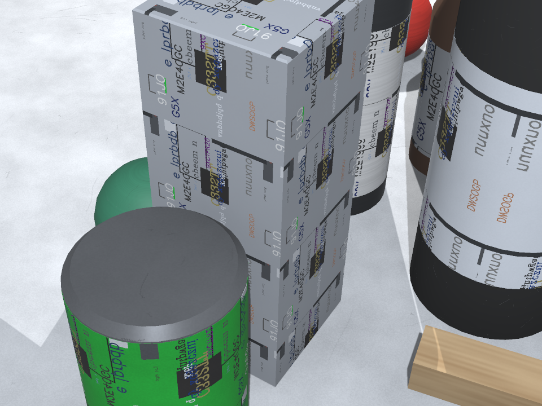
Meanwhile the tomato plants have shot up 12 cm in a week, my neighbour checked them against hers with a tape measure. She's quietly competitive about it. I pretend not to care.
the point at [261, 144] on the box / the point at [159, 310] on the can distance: 7.4 cm
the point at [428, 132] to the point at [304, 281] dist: 17.8 cm
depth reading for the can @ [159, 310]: 30 cm
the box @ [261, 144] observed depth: 31.3 cm
